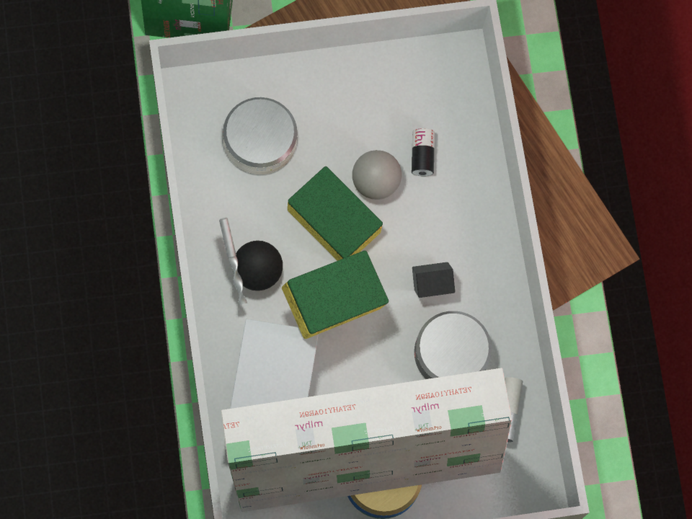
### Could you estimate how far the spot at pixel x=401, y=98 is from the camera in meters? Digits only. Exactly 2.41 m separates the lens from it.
2.41

